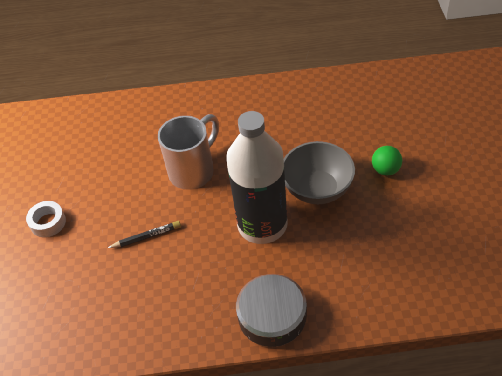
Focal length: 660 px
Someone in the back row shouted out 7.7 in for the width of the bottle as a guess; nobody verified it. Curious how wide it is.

2.6 in

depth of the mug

35.7 in

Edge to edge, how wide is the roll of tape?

1.9 in

